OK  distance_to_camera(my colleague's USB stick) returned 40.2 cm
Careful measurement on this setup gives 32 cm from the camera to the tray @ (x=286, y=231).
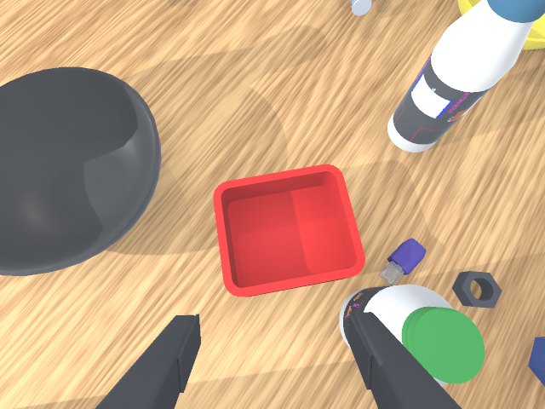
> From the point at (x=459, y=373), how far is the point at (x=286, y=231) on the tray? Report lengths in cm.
approximately 19.2 cm
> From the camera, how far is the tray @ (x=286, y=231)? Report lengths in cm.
32 cm
